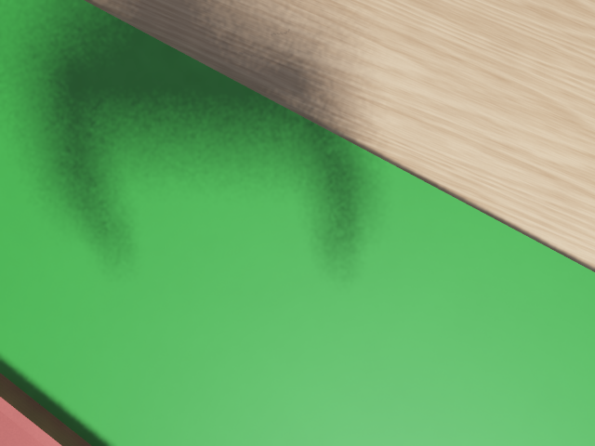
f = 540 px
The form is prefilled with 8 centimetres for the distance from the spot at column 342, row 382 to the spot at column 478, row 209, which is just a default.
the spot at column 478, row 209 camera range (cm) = 22
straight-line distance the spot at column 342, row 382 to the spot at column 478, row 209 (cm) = 9
